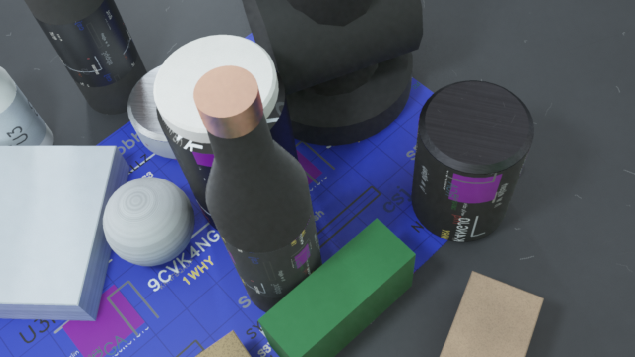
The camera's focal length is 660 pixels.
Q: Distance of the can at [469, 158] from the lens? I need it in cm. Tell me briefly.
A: It's 41.7 centimetres away.
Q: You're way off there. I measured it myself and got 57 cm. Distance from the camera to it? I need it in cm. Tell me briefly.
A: You said it's 57 centimetres.
